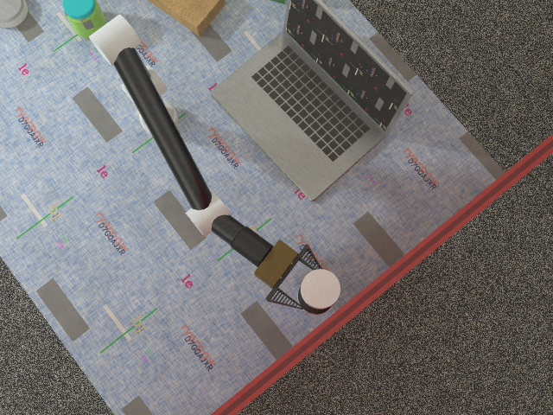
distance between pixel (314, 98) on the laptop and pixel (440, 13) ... 116.8cm
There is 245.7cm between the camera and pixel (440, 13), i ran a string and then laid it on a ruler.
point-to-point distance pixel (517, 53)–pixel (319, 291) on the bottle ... 161.3cm
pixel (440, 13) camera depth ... 245.7cm
